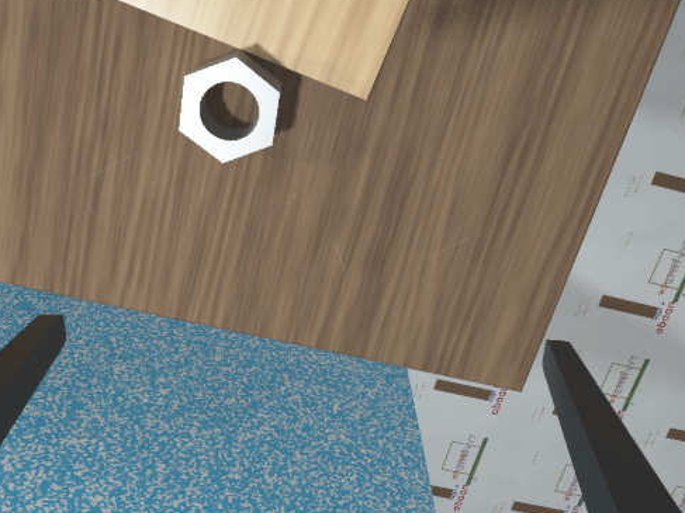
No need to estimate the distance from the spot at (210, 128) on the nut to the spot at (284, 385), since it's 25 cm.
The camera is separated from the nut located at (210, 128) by 24.4 cm.
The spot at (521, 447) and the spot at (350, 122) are 94.1 cm apart.
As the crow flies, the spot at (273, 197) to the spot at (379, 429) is 22.4 cm.
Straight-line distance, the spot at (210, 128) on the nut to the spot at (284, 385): 25 cm.
